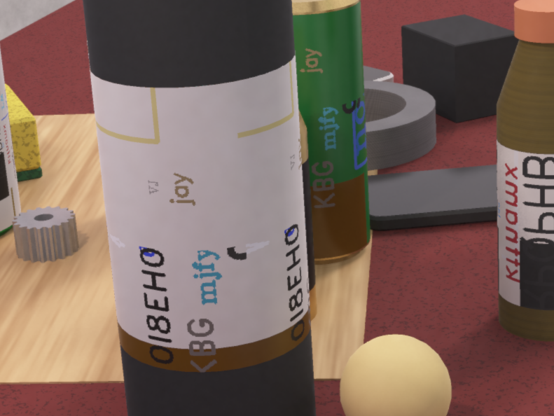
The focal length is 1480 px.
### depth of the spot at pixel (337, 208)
0.727 metres.

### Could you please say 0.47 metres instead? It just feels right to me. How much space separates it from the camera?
0.727 metres.

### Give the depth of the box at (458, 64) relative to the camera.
0.93 metres.

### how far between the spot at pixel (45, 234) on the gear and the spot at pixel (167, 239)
0.242 metres.

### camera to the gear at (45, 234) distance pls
0.762 metres.

